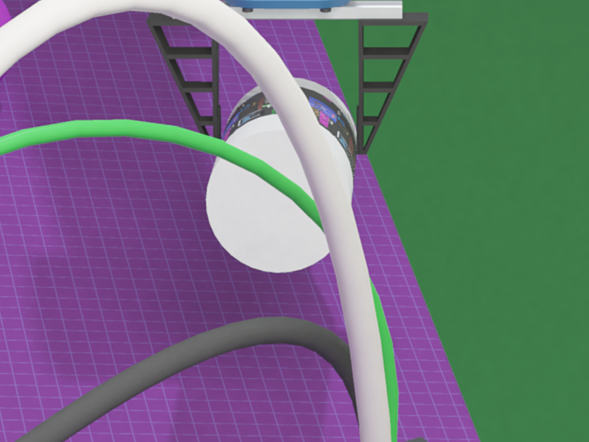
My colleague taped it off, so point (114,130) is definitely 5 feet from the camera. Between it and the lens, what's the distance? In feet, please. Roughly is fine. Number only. 5
